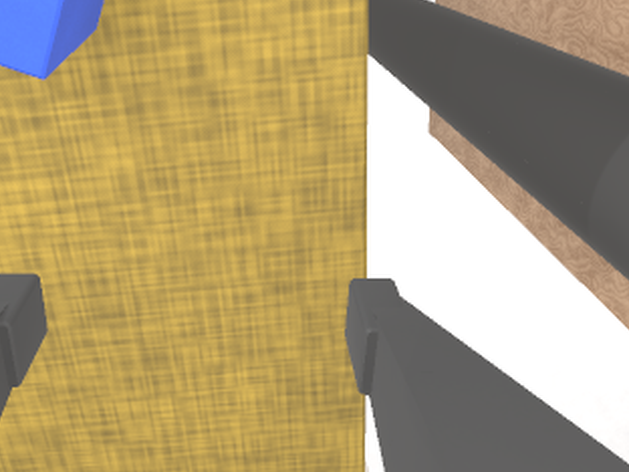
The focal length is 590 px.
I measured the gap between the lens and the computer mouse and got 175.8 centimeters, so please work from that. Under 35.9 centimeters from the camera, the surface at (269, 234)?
Yes
